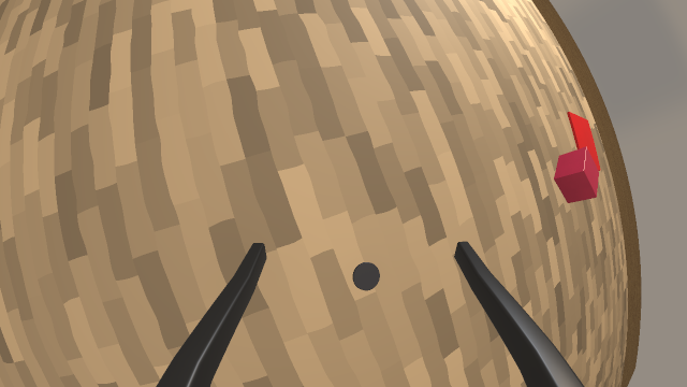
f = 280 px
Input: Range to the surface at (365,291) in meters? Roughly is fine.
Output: 0.17 m.
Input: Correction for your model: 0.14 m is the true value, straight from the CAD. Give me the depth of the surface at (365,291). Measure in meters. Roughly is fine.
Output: 0.14 m.
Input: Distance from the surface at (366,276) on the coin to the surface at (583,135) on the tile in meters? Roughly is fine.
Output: 0.35 m.
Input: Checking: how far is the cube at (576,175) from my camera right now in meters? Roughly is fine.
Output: 0.2 m.
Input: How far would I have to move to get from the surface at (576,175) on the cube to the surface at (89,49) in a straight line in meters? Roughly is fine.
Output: 0.39 m.
